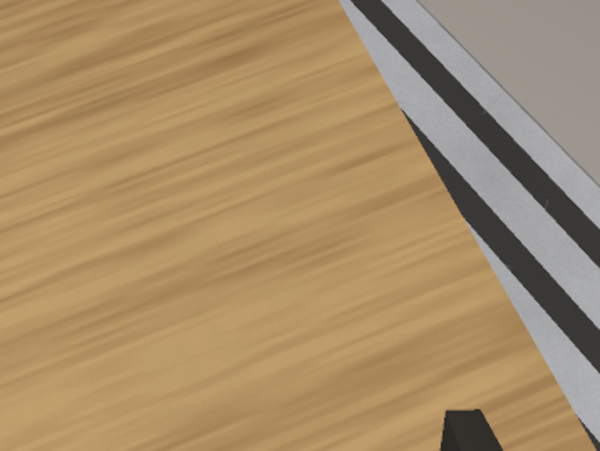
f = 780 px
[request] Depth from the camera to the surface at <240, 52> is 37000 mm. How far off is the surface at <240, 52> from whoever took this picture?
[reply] About 249 mm, going by the photo. Is 37000 mm a typo?
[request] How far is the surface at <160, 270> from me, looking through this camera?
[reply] 222 mm from the camera.
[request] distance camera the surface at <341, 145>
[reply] That's 238 mm.
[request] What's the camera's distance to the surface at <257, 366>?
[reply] It's 214 mm away.
